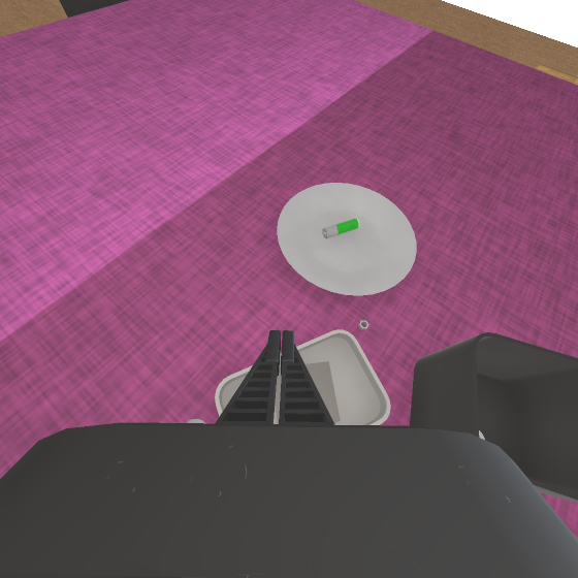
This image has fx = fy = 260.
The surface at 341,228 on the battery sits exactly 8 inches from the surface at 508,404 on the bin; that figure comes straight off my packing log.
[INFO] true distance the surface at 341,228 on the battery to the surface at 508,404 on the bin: 8 inches
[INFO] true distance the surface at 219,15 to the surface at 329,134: 15 inches
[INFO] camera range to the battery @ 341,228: 10 inches
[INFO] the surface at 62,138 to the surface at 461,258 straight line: 19 inches
